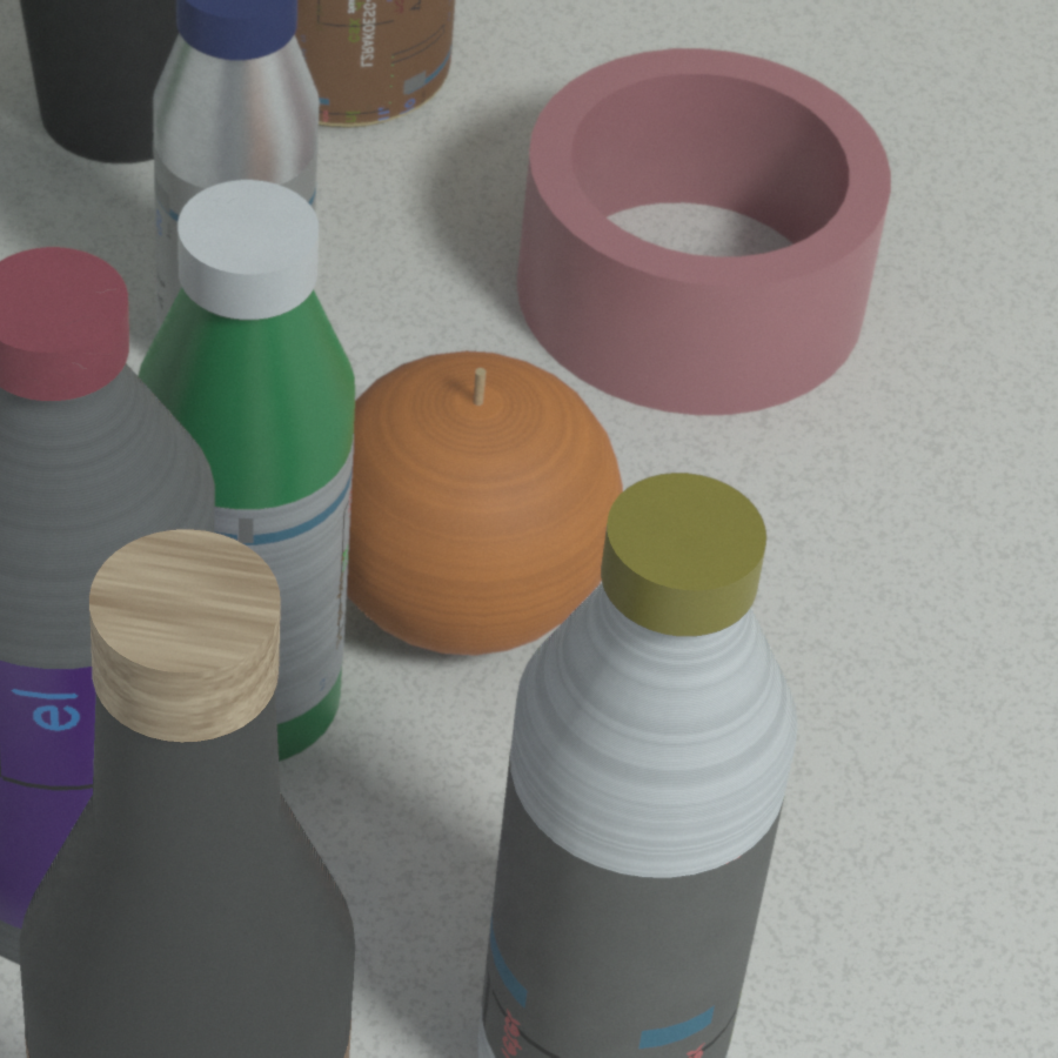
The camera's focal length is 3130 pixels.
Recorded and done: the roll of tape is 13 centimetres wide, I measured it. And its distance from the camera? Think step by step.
Physical size = 13.0 cm (from the question)
Edge pixels: (523, 212), (877, 251)
Apparent size = sqrt((877 - 523)**2 + (251 - 212)**2) = 356 px
Depth = focal length * physical size / apparent size = 3130 * 13.0 / 356 = 114.3 cm
